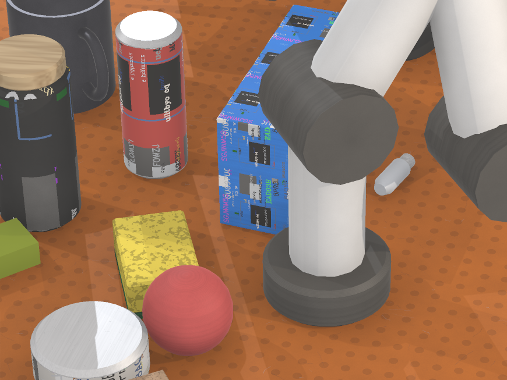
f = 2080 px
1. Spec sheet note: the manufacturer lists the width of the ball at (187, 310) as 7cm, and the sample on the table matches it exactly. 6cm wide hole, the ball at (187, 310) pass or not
No.
